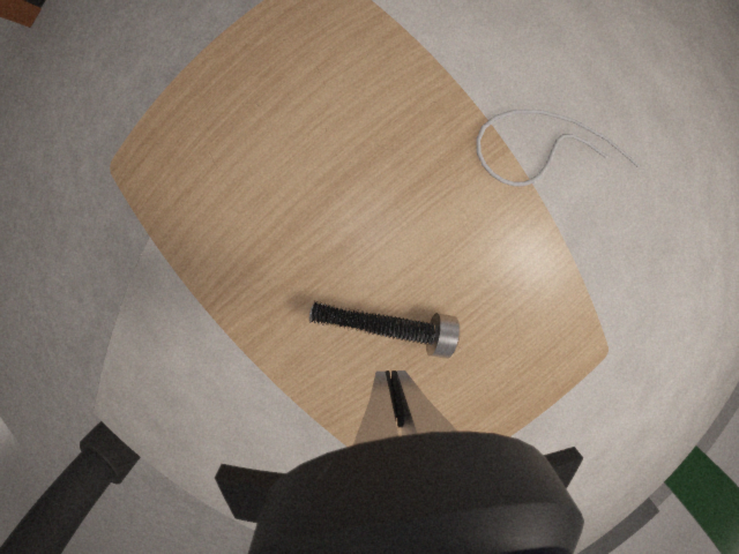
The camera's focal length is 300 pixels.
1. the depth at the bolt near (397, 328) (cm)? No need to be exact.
around 19 centimeters
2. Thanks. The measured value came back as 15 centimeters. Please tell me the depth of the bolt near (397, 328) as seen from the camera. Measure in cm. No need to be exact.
15 centimeters
